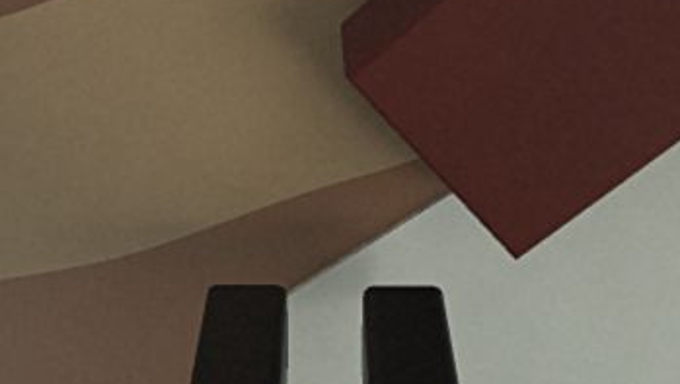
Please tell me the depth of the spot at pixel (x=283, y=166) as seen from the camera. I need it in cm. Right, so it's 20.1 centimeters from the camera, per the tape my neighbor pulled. The camera is 20.1 centimeters from the spot at pixel (x=283, y=166).
